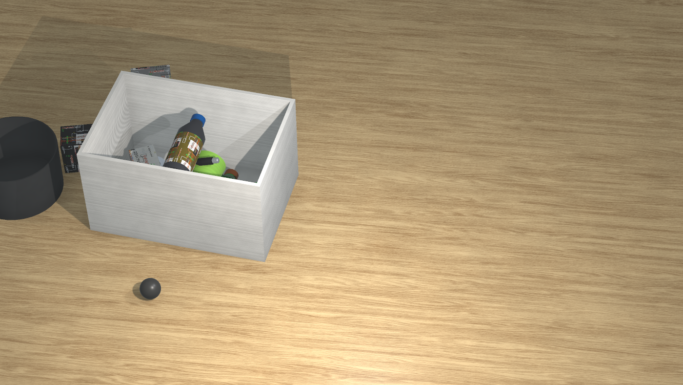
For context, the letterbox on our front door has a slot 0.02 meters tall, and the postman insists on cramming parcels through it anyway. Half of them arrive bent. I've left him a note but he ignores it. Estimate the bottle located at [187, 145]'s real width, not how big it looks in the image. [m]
About 0.06 meters.

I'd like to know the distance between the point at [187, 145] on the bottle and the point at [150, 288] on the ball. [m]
About 0.3 meters.

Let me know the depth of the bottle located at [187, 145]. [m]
About 3.16 meters.

